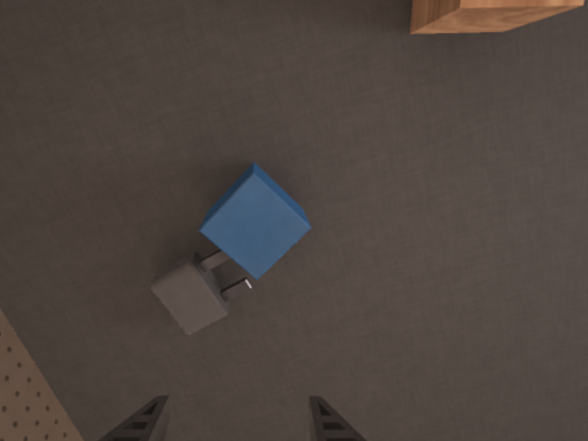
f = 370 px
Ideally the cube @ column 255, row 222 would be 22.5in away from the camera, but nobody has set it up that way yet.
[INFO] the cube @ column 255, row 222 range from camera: 6.7in
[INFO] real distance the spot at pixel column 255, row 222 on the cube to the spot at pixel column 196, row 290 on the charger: 2.3in
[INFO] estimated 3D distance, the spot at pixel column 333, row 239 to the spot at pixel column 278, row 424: 5.6in
